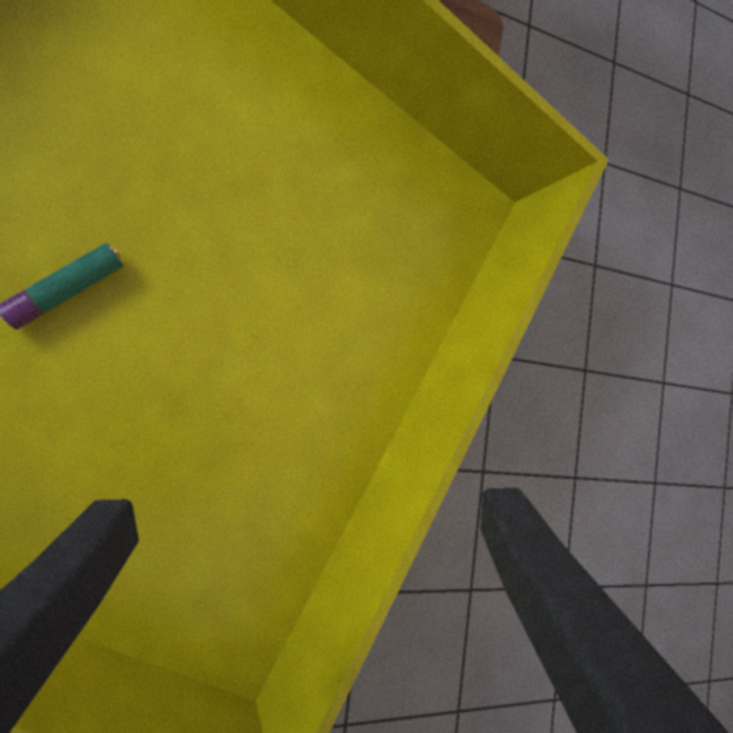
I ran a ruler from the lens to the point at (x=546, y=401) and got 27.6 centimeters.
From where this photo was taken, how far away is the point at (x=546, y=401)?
27.6 centimeters
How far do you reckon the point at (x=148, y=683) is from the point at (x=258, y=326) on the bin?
14.3 centimeters
